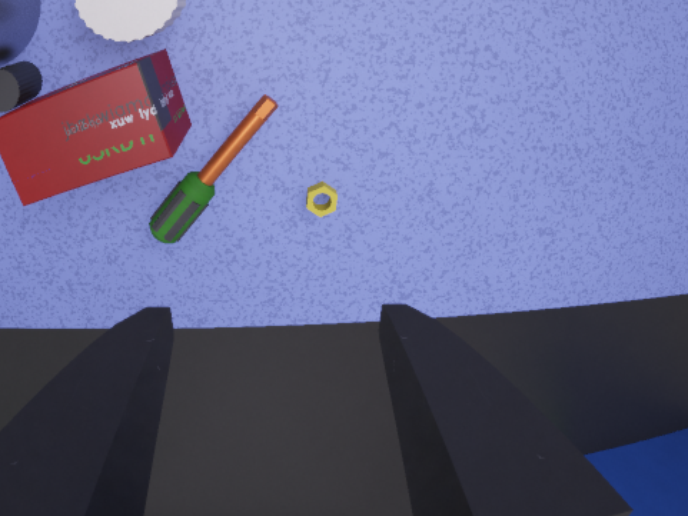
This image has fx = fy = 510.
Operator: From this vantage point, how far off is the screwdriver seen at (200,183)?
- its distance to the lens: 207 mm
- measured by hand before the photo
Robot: 207 mm
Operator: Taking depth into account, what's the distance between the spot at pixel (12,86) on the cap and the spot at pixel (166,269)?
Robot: 114 mm
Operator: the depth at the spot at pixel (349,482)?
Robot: 1129 mm
